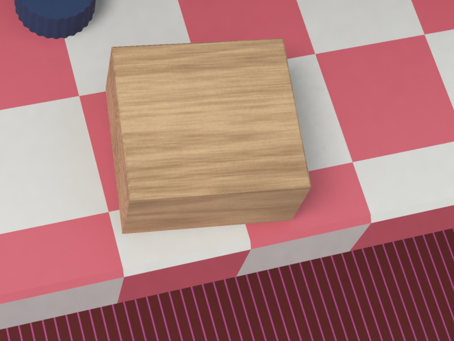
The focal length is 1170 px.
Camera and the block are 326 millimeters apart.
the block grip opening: 55 millimeters
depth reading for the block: 326 millimeters
